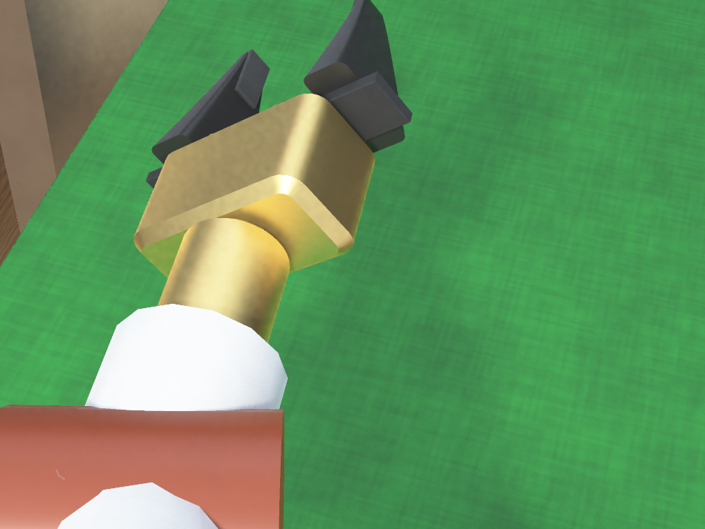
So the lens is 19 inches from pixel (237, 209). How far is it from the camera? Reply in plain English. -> The range from the camera to pixel (237, 209) is 19 inches.
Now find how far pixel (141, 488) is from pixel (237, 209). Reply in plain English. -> In the real scene, pixel (237, 209) and pixel (141, 488) are separated by 5.2 inches, point to point.
